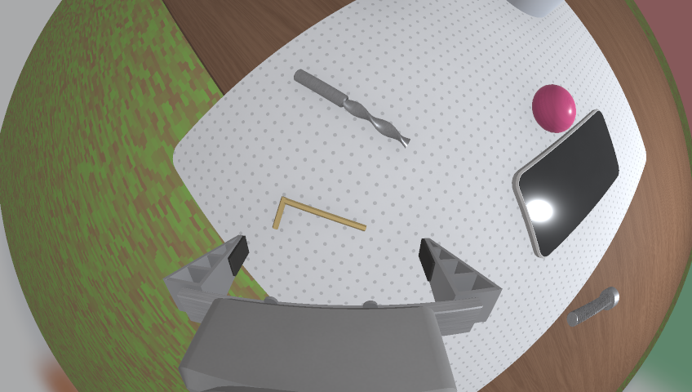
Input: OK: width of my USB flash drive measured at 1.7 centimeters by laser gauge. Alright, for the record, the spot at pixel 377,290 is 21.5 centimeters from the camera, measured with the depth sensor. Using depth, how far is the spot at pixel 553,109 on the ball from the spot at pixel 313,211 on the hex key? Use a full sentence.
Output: The spot at pixel 553,109 on the ball and the spot at pixel 313,211 on the hex key are 24.7 centimeters apart.
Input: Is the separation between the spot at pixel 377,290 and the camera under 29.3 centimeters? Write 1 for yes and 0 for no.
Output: 1
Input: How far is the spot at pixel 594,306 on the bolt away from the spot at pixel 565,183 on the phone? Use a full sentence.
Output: In the real scene, the spot at pixel 594,306 on the bolt and the spot at pixel 565,183 on the phone are separated by 19.2 centimeters, point to point.
